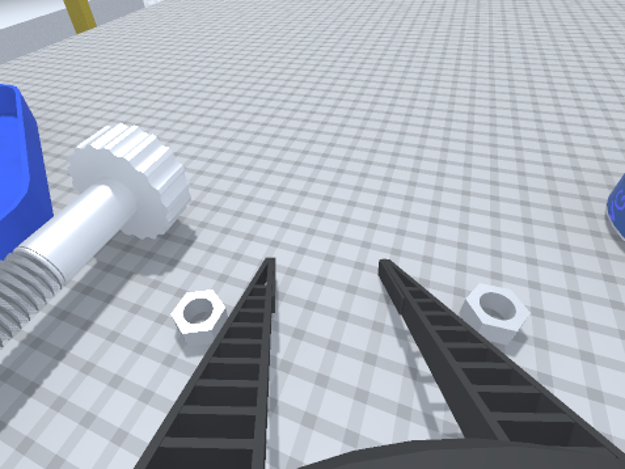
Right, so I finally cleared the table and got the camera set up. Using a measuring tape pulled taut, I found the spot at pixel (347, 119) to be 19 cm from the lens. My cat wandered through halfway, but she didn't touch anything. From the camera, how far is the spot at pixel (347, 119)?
19 cm.
